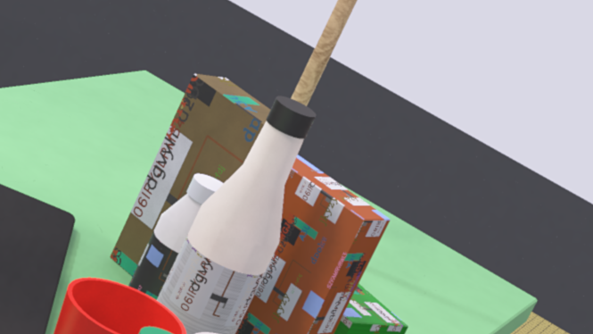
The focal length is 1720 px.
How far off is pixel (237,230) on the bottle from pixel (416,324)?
47.1 cm

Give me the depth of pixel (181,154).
138.2 cm

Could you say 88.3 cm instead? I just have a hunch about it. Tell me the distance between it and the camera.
138.2 cm

